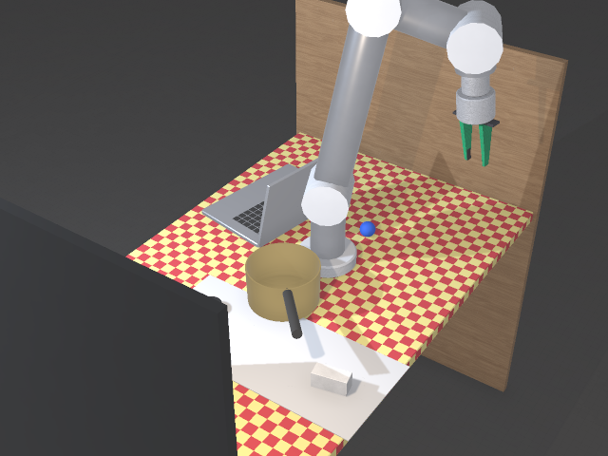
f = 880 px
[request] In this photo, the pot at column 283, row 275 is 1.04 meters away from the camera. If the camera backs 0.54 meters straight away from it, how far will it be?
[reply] That comes to 1.58 meters.
